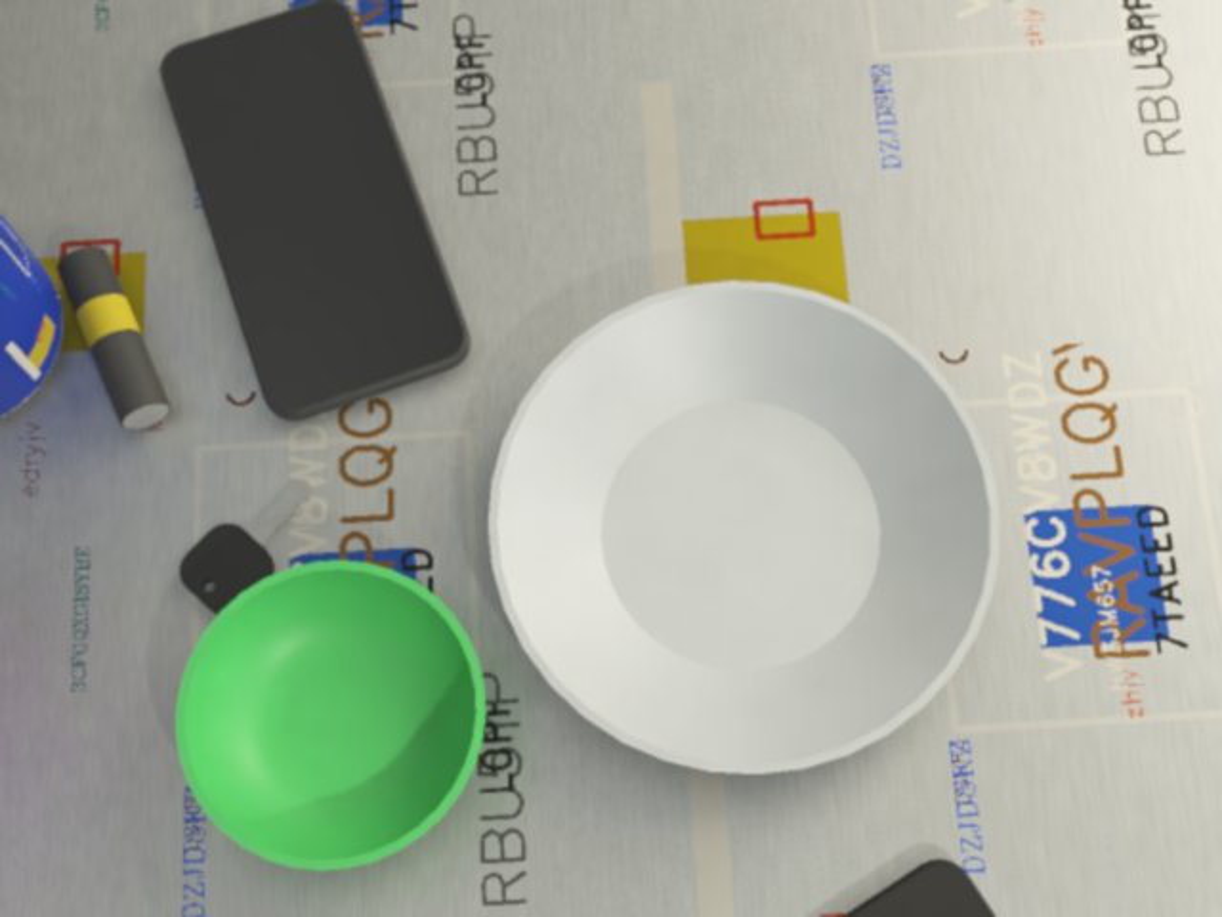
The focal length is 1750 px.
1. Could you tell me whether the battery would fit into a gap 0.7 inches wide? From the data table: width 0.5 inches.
Yes.
